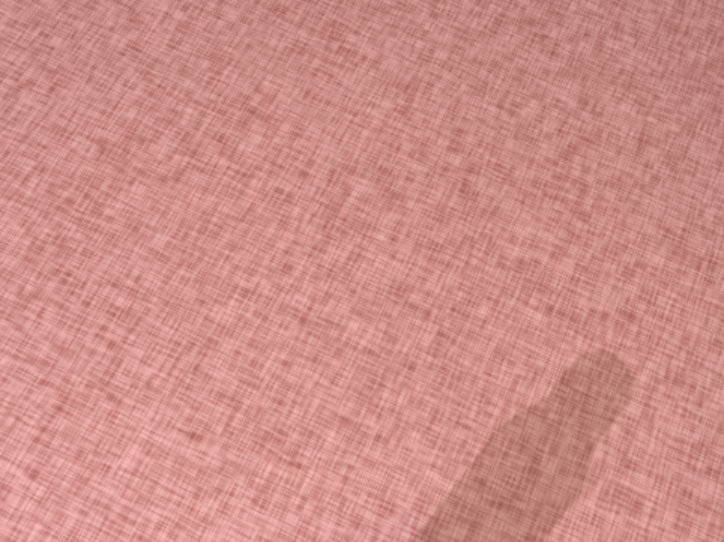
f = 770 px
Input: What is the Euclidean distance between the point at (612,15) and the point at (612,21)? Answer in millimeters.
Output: The point at (612,15) and the point at (612,21) are 5 millimetres apart.
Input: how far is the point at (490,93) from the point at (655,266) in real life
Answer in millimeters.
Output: The point at (655,266) and the point at (490,93) are 148 millimetres apart.
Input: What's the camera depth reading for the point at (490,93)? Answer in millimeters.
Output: Along the camera's viewing axis, the point at (490,93) is 485 millimetres out.
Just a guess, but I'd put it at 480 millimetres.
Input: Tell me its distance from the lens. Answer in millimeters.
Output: The distance from the camera to the point at (490,93) is 485 millimetres.
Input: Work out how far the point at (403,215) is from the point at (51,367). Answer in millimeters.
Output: Measured point to point, the point at (403,215) and the point at (51,367) are 212 millimetres apart.
